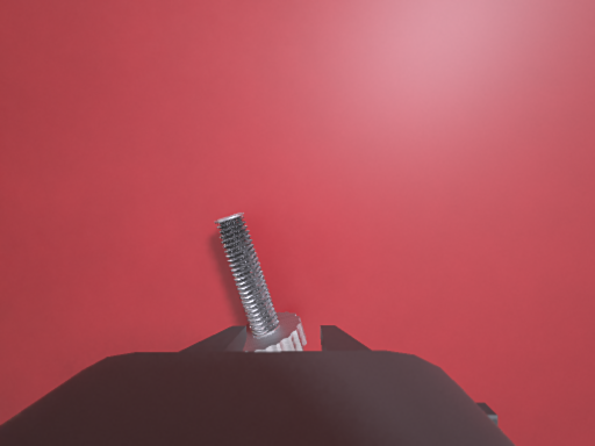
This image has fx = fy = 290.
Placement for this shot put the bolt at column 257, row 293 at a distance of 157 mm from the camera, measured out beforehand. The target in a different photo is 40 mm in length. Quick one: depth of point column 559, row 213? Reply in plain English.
Point column 559, row 213 sits 166 mm from the camera.
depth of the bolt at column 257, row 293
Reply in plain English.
Along the camera's viewing axis, the bolt at column 257, row 293 is 157 mm out.
